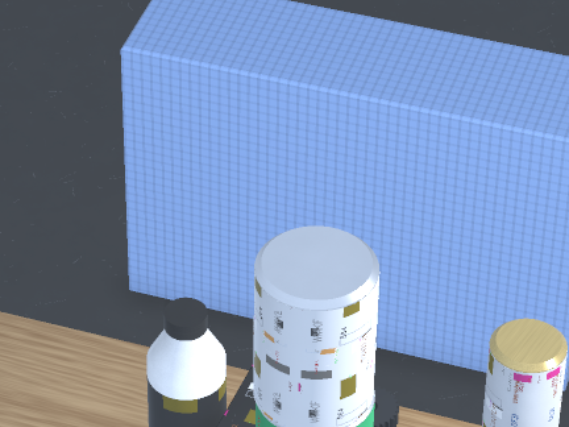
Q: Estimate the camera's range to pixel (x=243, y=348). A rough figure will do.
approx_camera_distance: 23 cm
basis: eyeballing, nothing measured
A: 332 cm.
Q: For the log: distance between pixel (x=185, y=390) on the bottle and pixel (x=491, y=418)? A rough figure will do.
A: 21 cm.
